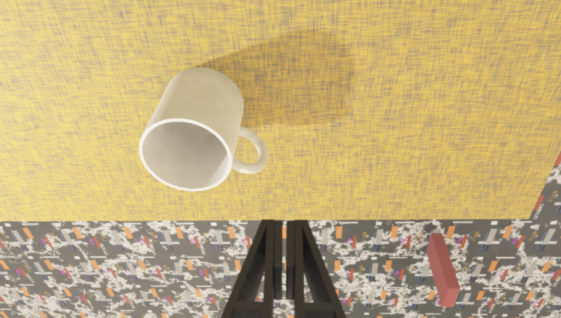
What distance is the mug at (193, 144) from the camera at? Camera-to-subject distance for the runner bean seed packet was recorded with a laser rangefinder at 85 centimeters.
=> 45.5 centimeters
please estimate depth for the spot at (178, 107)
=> 36.6 centimeters
